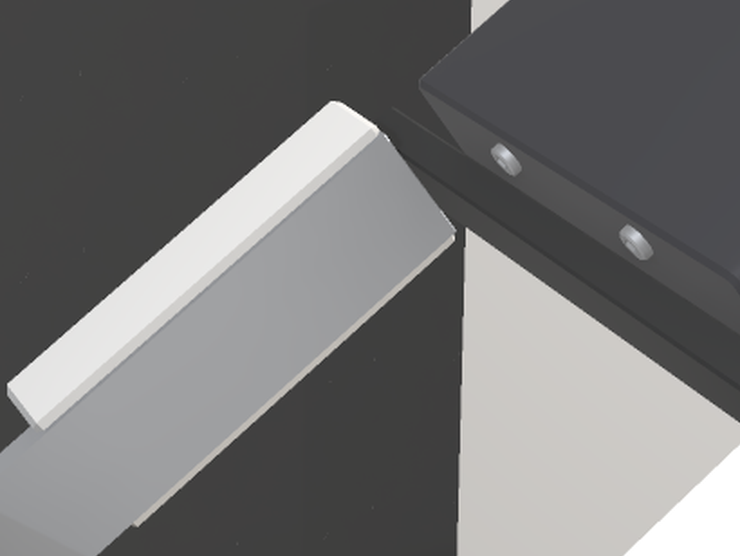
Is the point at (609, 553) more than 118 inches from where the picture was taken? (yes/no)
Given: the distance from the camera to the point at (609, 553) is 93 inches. No.
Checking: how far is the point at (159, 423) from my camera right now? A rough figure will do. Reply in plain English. The depth is 13 inches.
